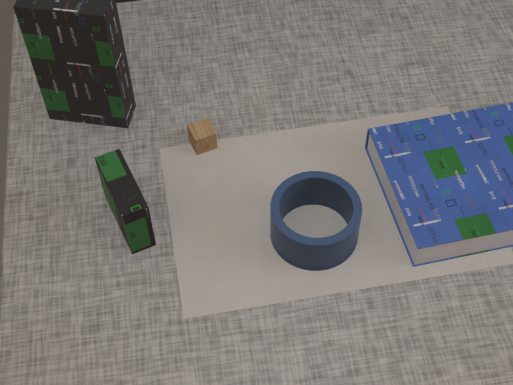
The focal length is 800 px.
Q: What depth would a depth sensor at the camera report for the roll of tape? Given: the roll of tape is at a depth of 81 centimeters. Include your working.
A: Distance ≈ 81.0 cm (given)
So the depth is 81.0 cm.
